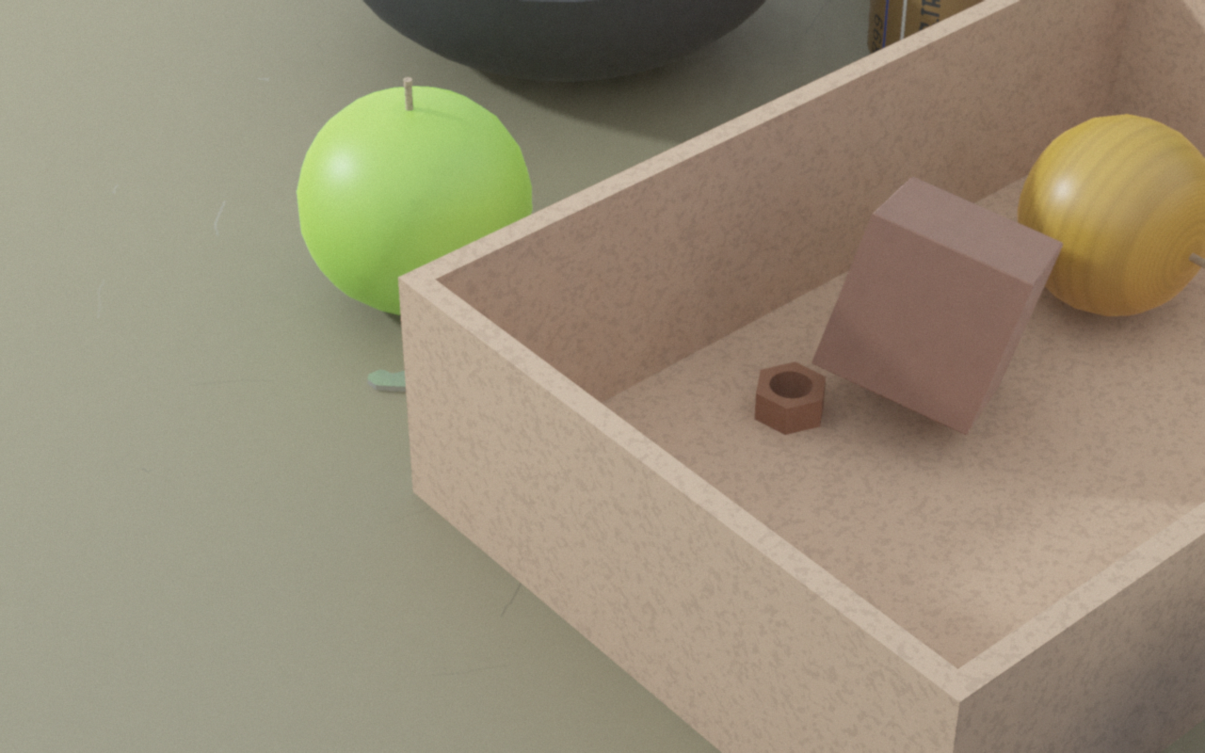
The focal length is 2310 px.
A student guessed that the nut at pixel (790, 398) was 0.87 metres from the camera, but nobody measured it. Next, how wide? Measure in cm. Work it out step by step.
Distance ≈ 66.7 cm
Opposite edges: (755, 395), (823, 401)
Size in pixels = √((823 - 755)² + (401 - 395)²) = 68 px
Physical size = distance · size in pixels / focal length = 66.7 · 68 / 2310 = 2.0 cm
